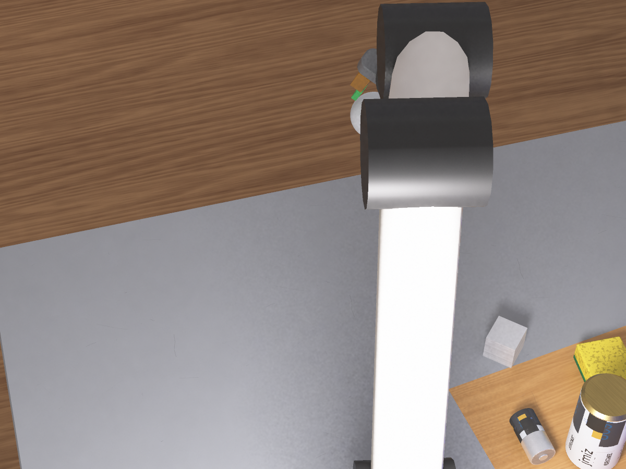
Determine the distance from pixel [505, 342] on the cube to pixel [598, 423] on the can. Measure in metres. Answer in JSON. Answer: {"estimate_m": 0.2}
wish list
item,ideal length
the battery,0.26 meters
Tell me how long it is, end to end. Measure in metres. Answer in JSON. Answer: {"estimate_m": 0.07}
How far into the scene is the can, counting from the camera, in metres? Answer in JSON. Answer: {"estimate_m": 1.47}
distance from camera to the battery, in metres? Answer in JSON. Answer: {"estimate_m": 1.54}
